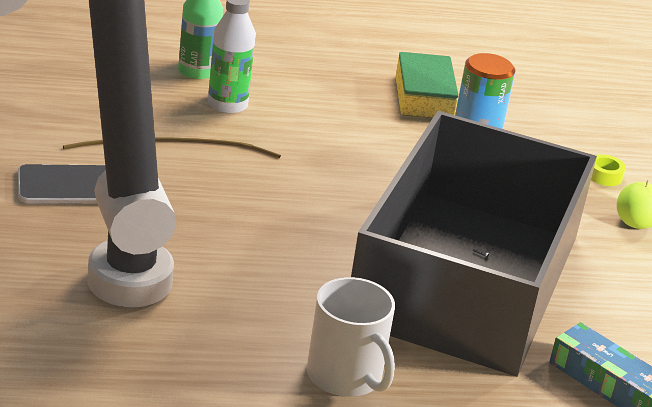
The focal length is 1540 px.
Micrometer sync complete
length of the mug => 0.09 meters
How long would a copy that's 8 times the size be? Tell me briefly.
Going by the figure you gave, it's 0.72 meters.
